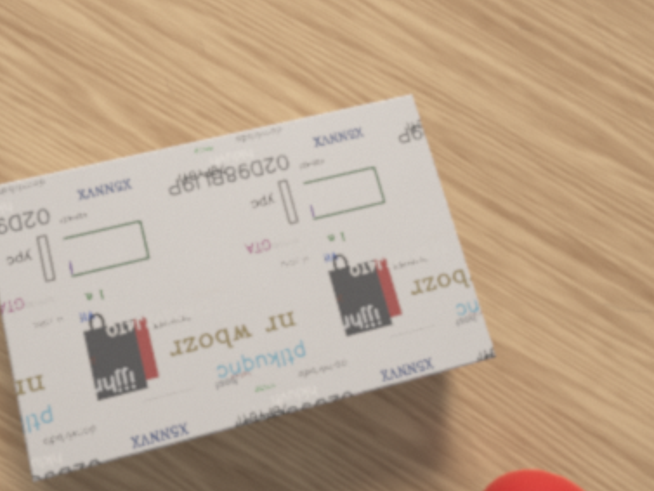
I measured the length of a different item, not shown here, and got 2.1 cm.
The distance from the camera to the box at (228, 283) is 19.5 cm.
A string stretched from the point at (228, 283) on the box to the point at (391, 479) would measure 11 cm.
